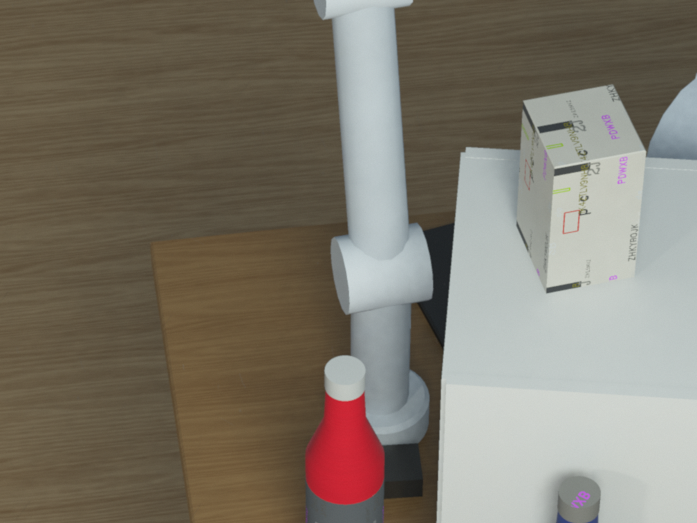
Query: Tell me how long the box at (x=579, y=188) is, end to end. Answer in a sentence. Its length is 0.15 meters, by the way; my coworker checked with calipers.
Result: The overall length of the box at (x=579, y=188) works out to 0.15 meters.
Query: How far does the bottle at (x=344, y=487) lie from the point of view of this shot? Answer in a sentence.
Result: The camera is separated from the bottle at (x=344, y=487) by 2.47 meters.
